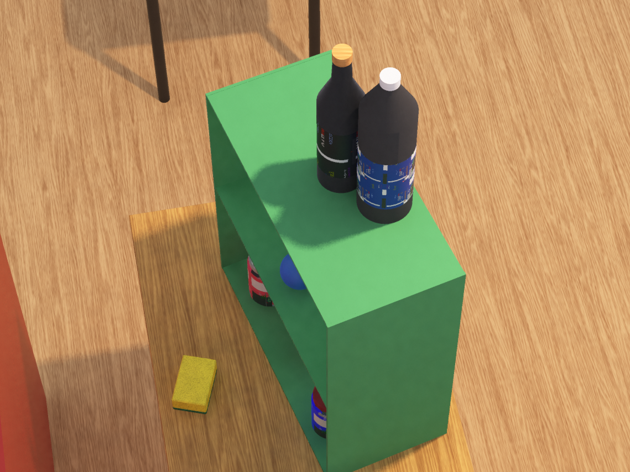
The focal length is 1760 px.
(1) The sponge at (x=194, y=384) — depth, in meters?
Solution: Somewhere near 3.13 meters.
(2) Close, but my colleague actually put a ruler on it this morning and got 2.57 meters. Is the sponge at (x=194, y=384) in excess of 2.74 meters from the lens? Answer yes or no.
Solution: no
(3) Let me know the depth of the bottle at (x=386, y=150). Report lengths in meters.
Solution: The depth is 2.11 meters.
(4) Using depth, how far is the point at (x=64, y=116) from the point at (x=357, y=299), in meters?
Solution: 1.54 meters
